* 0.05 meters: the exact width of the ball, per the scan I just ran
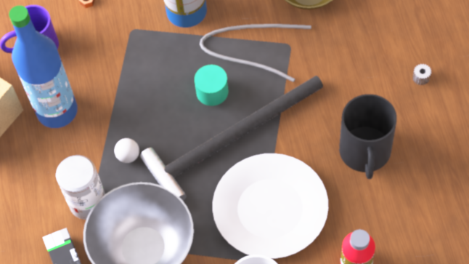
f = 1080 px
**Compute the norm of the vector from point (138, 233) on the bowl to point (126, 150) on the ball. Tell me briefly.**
0.18 meters

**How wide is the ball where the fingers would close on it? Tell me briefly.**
Using the given value, 0.05 meters.

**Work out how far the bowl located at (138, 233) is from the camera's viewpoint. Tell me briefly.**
That's 2.3 meters.

